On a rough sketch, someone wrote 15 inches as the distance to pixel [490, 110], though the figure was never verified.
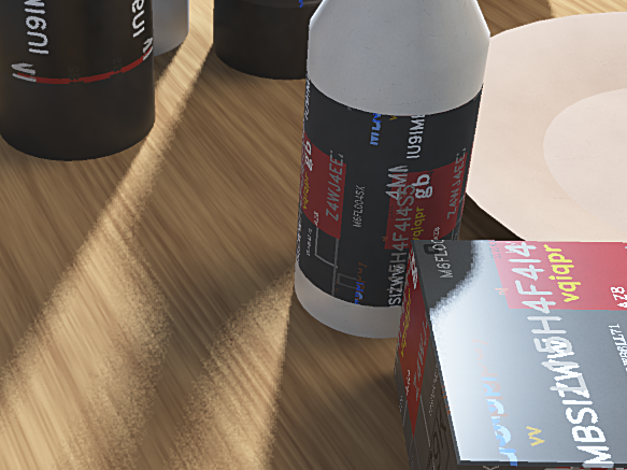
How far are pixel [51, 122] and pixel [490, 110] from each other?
8 inches

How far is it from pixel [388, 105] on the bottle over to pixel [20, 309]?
6.4 inches

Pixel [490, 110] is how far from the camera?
21 inches

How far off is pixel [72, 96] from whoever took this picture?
19 inches

